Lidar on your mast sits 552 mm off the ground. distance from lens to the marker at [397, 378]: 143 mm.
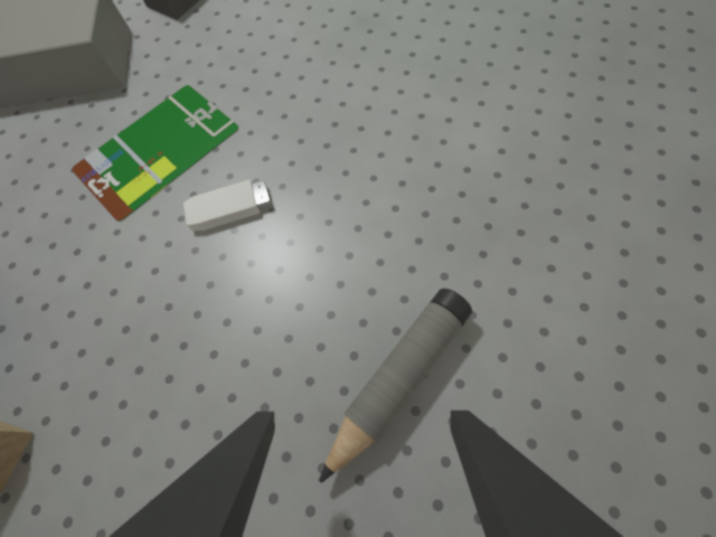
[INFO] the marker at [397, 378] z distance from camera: 143 mm.
